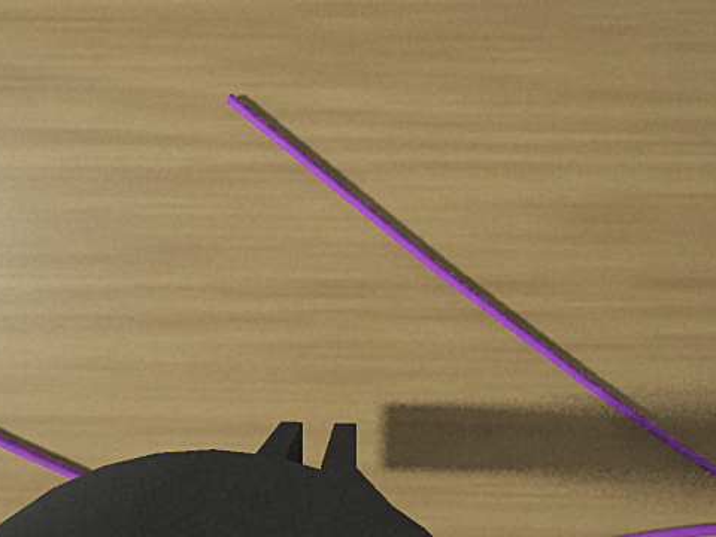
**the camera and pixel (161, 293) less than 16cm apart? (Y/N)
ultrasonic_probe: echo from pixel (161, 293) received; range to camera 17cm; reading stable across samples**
N

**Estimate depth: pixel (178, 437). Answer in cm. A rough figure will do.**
The camera is separated from pixel (178, 437) by 17cm.

